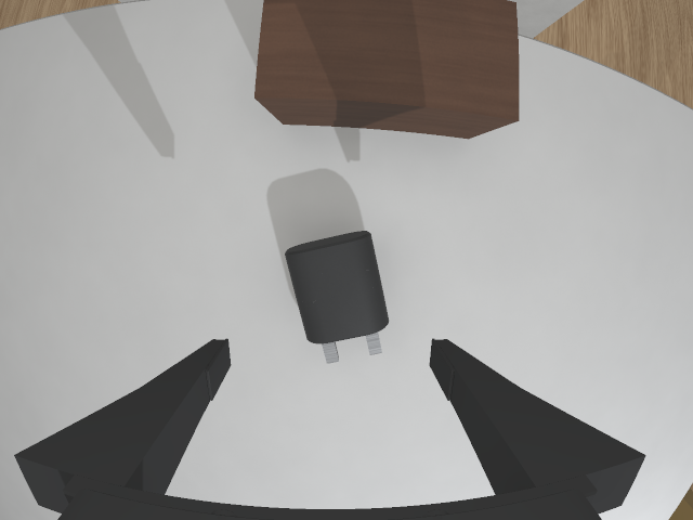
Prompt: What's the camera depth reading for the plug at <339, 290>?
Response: The plug at <339, 290> sits 6.7 in from the camera.

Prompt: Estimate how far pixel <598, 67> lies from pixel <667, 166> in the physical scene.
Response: Pixel <667, 166> and pixel <598, 67> are 3.1 in apart.

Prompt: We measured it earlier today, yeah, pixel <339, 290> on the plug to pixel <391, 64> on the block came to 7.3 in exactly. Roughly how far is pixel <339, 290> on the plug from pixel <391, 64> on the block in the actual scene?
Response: The Euclidean distance from pixel <339, 290> on the plug to pixel <391, 64> on the block measures 7.3 in.

